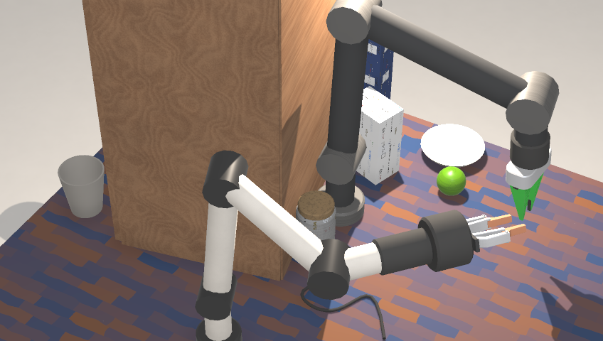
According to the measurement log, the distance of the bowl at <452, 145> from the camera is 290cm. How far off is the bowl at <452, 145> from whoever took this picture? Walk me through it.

Distance = 290.0 cm (as stated)
So the depth is 290.0 cm.
